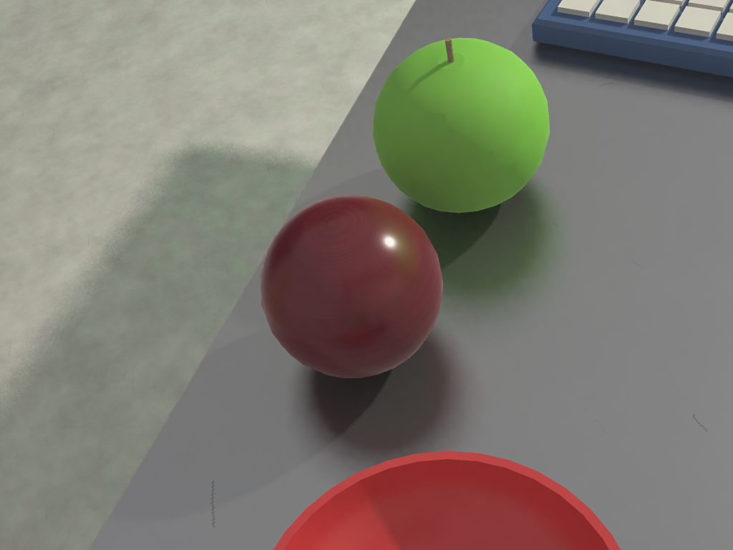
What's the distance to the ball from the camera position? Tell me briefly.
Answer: Close to 344 millimeters.
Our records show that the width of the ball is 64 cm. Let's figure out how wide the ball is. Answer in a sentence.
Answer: It looks closer to 64 millimeters, so I'd double-check that 64 cm.
